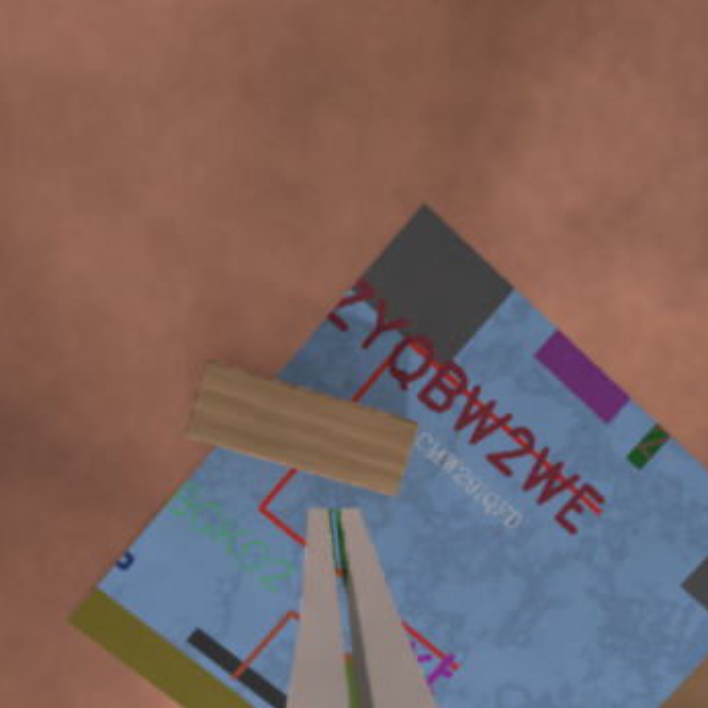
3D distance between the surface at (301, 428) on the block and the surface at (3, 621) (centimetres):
22
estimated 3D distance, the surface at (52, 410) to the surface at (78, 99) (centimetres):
17
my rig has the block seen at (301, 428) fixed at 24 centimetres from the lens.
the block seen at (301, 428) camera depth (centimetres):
24
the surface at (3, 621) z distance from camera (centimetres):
23
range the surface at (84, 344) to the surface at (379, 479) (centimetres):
18
